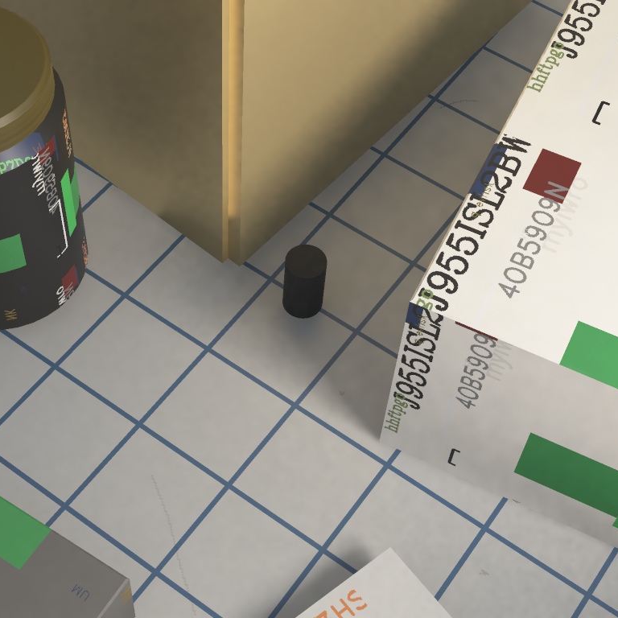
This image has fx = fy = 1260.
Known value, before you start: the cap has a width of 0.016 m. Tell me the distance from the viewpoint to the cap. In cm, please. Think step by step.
True size = 1.6 cm (given)
Opposite edges: (284, 280), (324, 283)
Size in the image = √((324 - 284)² + (283 - 280)²) = 40 px
Distance = focal length · true size / size in the image = 1260 · 1.6 / 40 = 50.4 cm
